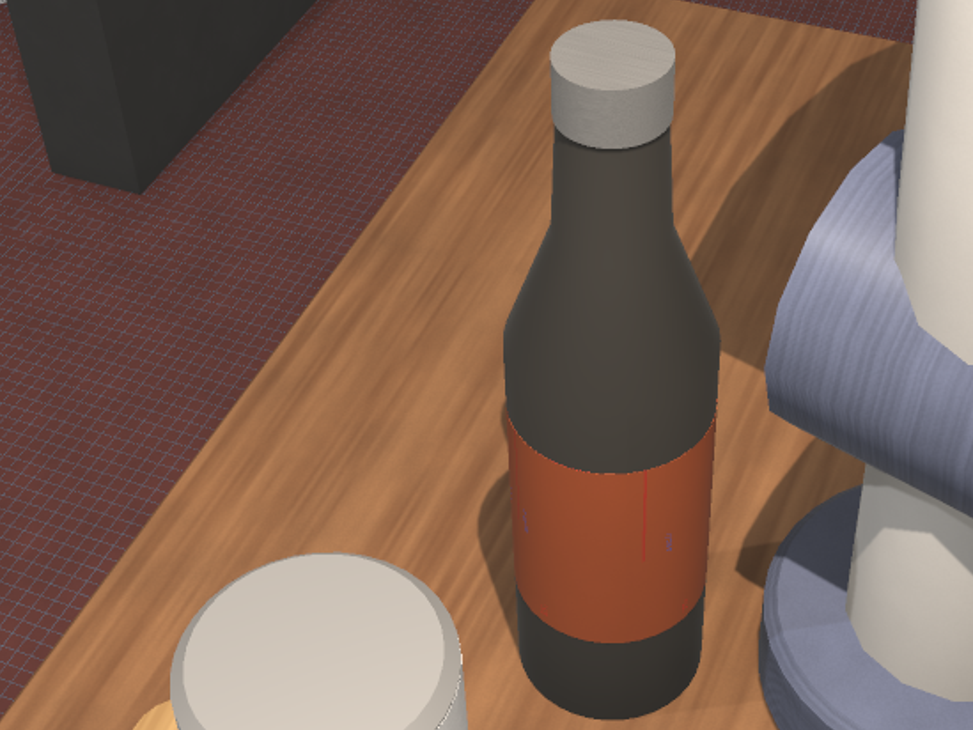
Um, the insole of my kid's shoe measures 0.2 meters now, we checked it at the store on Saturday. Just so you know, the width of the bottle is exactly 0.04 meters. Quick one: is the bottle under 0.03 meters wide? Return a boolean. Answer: False
